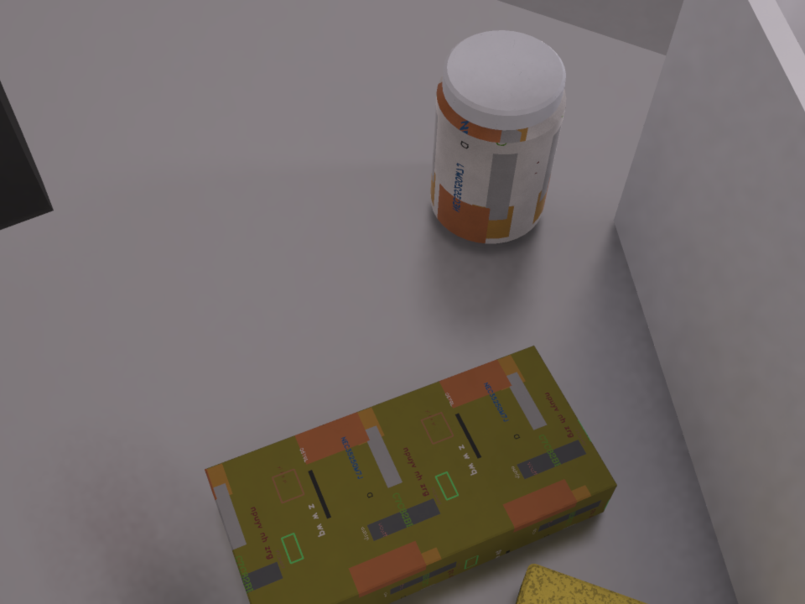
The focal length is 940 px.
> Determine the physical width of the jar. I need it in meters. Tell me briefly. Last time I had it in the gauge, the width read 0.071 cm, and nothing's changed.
About 0.071 m, going by the photo. Is 0.071 cm a typo?
